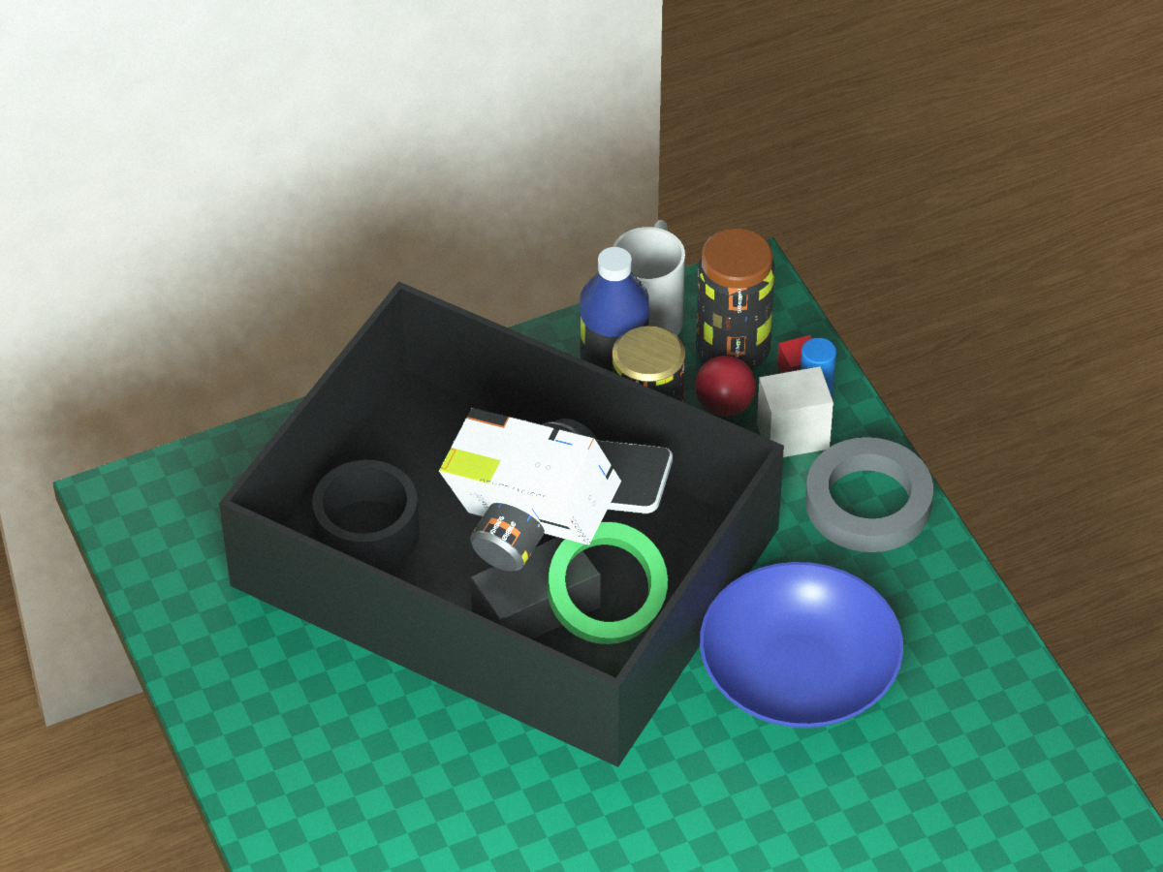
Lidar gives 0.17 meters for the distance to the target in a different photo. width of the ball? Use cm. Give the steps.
Depth ≈ 317.8 cm
Edges: (695, 386), (755, 386)
Size in pixels = 755 - 695 = 60 px
Focal length ≈ 3430 px
True size = depth × size in pixels / focal length = 317.8 × 60 / 3430 = 5.6 cm
